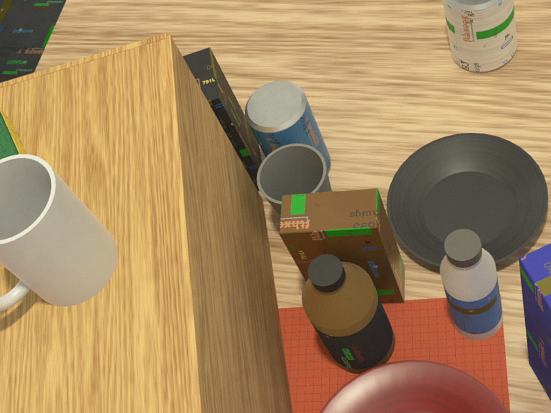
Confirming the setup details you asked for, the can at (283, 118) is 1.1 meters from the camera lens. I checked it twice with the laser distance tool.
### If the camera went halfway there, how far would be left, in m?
0.55

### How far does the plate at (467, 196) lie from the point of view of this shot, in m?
1.14

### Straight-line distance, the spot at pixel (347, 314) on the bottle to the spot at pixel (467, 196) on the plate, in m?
0.296

